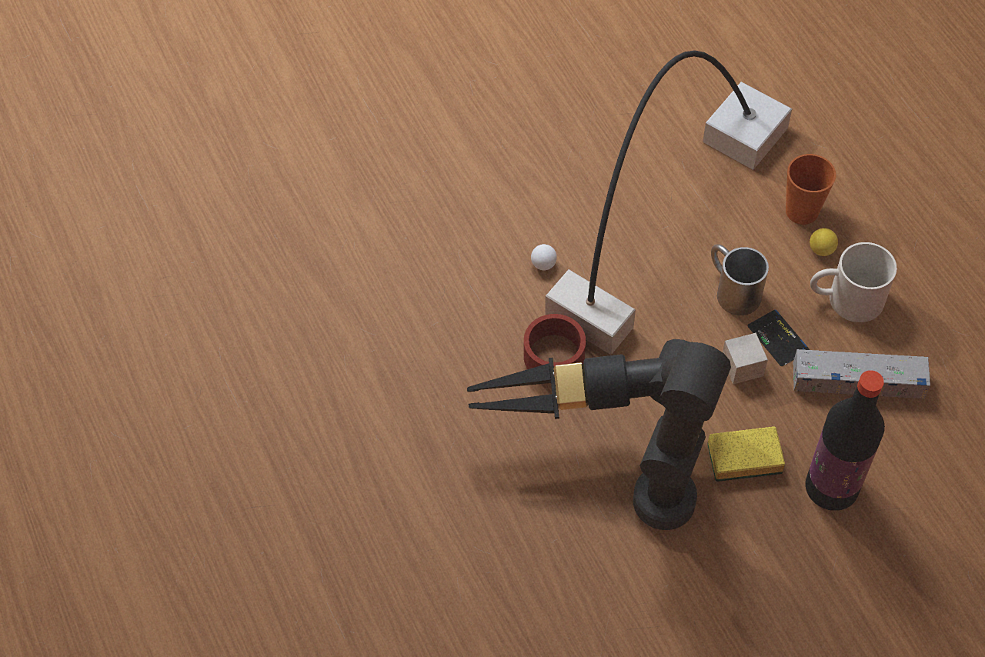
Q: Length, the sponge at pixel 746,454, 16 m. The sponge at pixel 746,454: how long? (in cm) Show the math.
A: 16 m can't be right, so I'll go by the picture.
Depth ≈ 224.4 cm
Edges: (710, 458), (781, 449)
Apparent span = √((781 - 710)² + (458 - 449)²) = 72 px
Focal length ≈ 1590 px
Real span = depth · apparent span / focal length = 224.4 · 72 / 1590 = 10.2 cm
